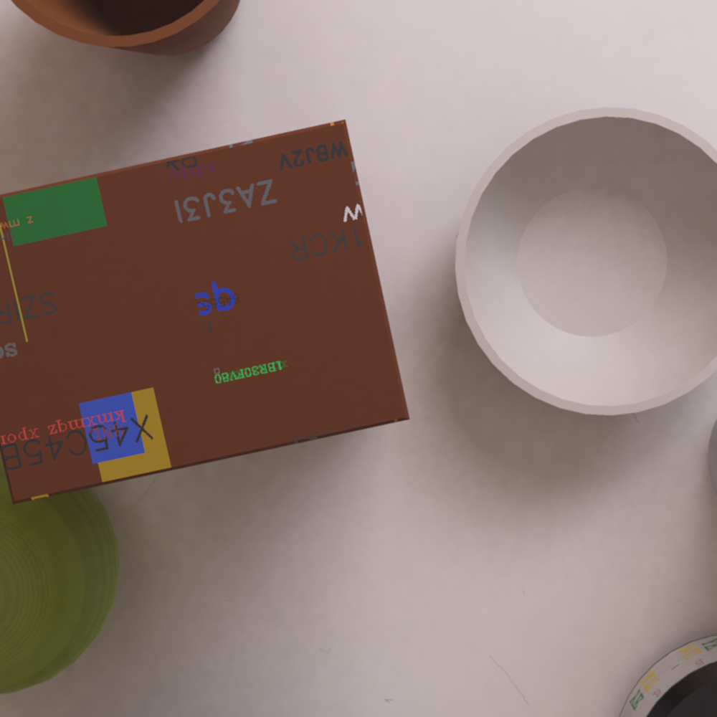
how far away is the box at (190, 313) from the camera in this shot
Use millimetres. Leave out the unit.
303
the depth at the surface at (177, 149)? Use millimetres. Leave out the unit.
472
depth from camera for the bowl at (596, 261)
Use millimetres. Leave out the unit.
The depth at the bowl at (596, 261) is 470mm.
470
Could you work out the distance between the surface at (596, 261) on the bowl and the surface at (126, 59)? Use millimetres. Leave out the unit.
176
